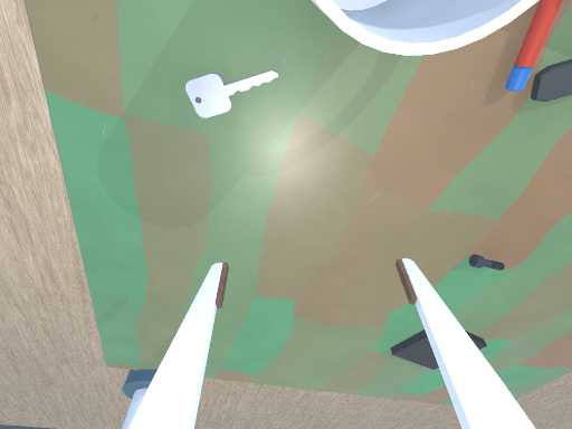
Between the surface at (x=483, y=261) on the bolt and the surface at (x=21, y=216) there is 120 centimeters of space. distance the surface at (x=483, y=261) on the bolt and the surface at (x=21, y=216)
120 centimeters

